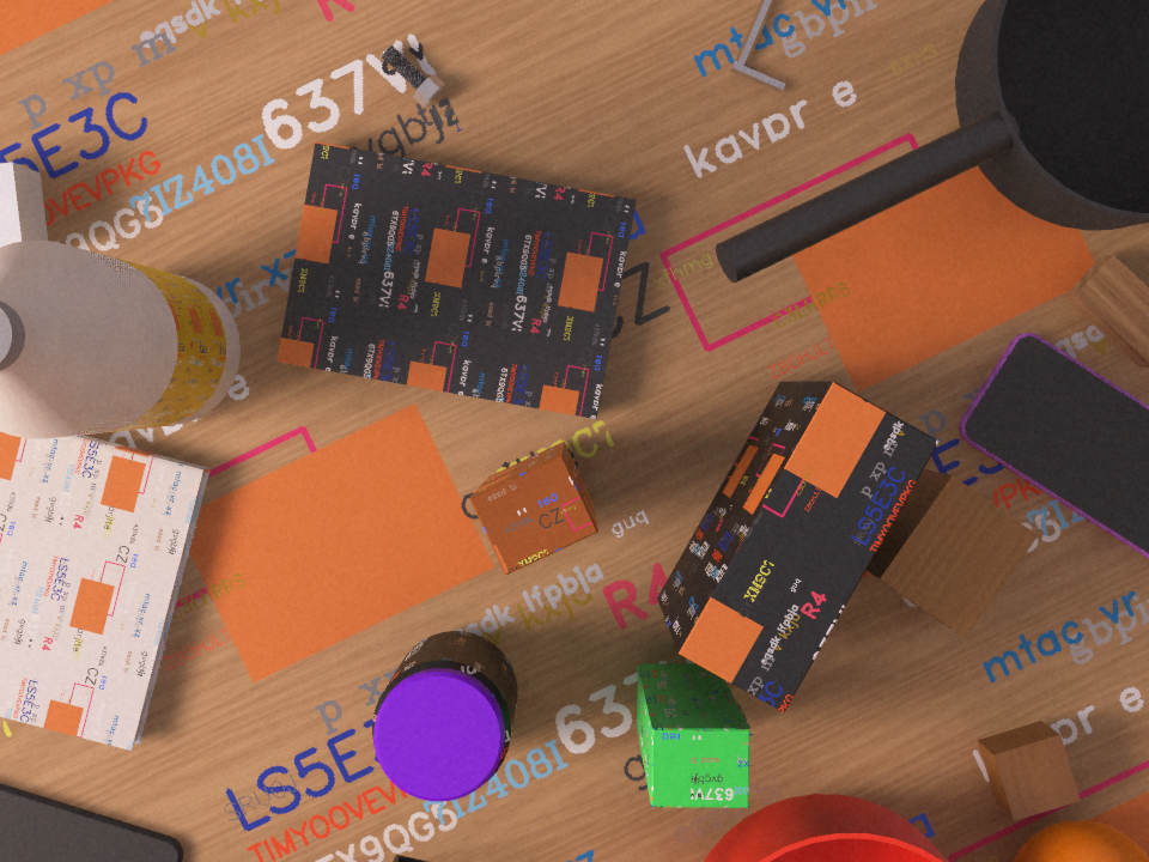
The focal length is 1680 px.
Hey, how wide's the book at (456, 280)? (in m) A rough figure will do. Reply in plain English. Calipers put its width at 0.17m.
The answer is 0.17m.
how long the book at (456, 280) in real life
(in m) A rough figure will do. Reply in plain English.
It's 0.25m long.
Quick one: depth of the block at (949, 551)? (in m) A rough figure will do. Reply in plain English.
The depth is 1.21m.
